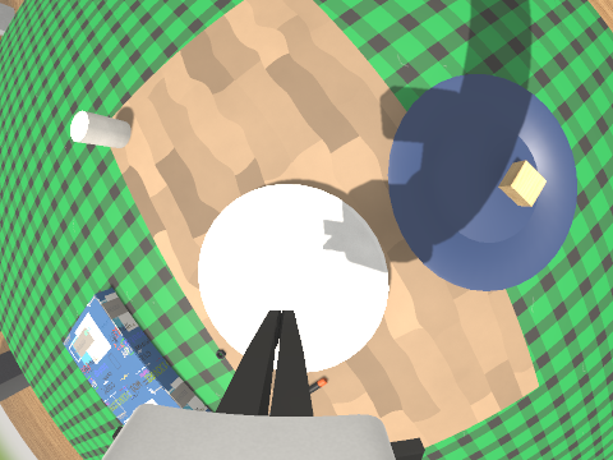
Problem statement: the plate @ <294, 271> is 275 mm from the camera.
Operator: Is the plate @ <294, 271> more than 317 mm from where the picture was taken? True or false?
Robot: False.
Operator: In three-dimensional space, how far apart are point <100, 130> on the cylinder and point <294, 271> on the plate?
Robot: Roughly 245 mm.
